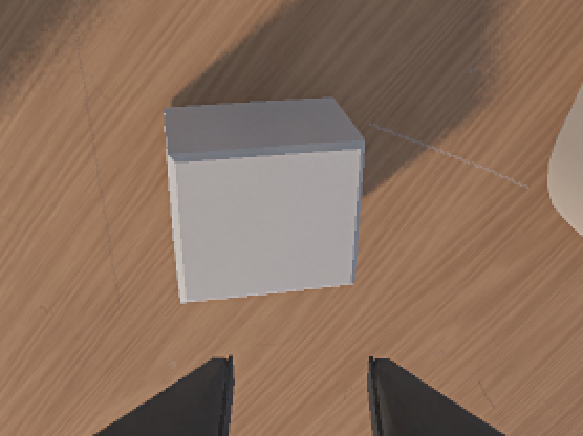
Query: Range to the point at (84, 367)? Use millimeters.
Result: 176
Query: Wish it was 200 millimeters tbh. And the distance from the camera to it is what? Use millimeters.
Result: 176
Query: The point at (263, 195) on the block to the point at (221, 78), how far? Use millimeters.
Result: 31
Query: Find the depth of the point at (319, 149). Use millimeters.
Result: 127
